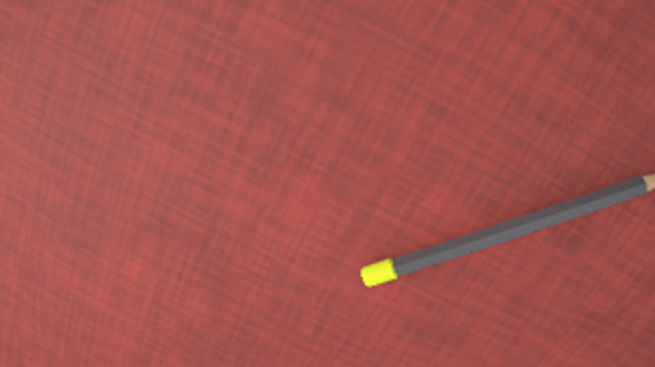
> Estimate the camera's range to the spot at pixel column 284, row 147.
8.5 in.
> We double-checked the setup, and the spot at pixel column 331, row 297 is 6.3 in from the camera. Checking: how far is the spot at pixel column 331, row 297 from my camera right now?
6.3 in.
